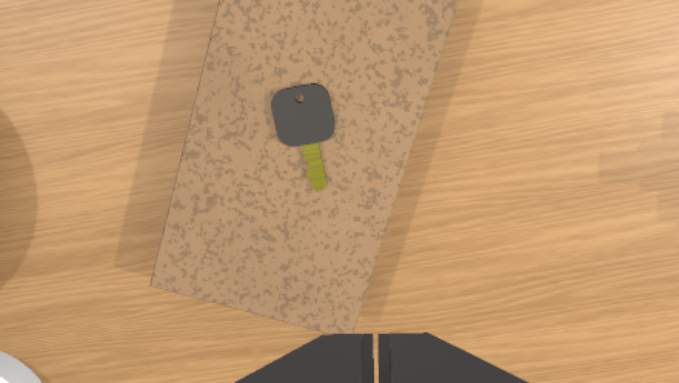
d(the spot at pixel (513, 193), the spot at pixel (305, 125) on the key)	12 centimeters
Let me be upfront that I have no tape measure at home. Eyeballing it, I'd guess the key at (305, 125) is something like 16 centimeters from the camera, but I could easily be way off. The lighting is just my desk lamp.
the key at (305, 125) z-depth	31 centimeters
